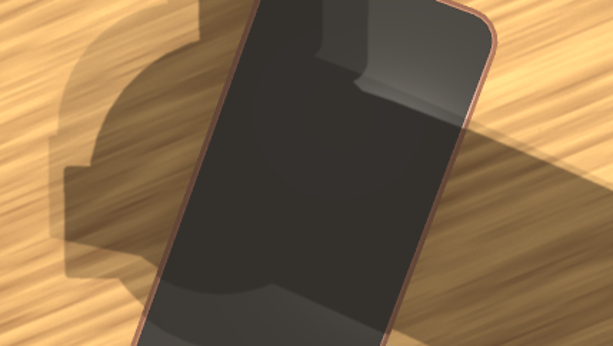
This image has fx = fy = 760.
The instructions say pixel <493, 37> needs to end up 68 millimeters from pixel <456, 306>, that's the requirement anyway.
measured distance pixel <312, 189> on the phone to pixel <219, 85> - 45 millimeters.
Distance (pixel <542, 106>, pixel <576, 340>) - 77 millimeters.
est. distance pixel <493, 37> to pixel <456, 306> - 86 millimeters.
